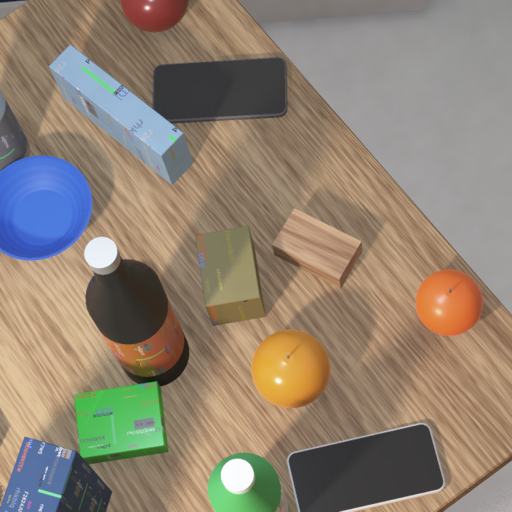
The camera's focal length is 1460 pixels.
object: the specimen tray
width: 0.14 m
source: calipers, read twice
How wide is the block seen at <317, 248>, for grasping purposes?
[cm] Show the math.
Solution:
Distance from the camera ≈ 157.7 cm
Edge pixels: (305, 271), (328, 225)
Size in the image = √((328 - 305)² + (271 - 225)²) = 51 px
Physical size = distance from the camera × size in the image / focal length = 157.7 × 51 / 1460 = 5.5 cm
